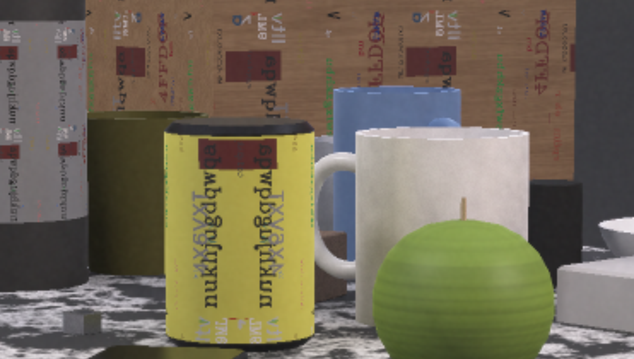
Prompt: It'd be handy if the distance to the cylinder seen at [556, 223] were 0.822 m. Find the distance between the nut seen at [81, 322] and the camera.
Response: 1.174 m.

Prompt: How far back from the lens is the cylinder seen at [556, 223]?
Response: 1.34 m.

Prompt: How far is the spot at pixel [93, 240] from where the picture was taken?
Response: 1.412 m.

